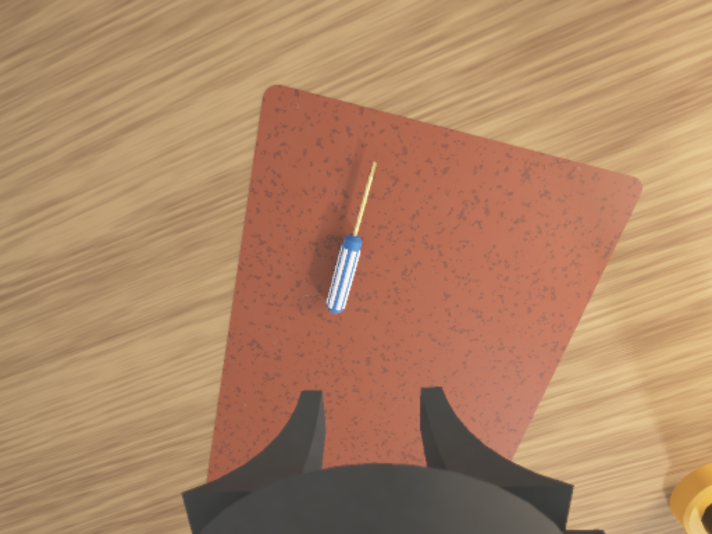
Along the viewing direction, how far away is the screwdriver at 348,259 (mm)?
289 mm.

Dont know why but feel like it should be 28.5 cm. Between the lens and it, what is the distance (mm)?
289 mm.

